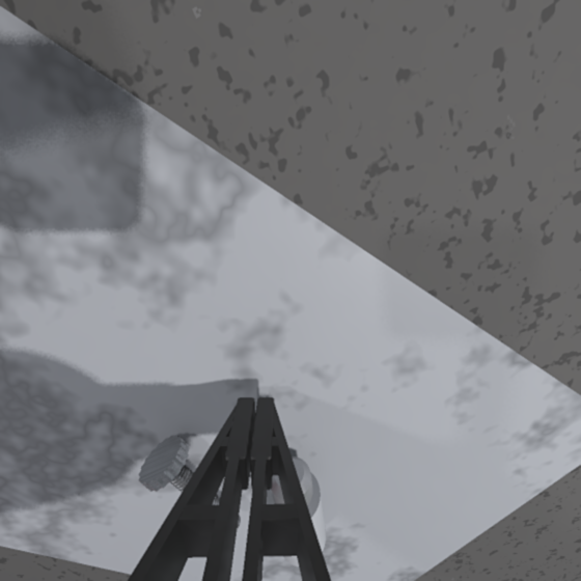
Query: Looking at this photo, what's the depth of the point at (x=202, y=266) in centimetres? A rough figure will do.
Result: 9 centimeters
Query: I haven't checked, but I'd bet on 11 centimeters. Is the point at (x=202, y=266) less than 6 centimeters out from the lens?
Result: no
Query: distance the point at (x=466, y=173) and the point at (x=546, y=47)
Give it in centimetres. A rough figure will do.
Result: 3 centimeters
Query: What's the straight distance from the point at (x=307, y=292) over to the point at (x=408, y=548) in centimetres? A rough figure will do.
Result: 18 centimeters
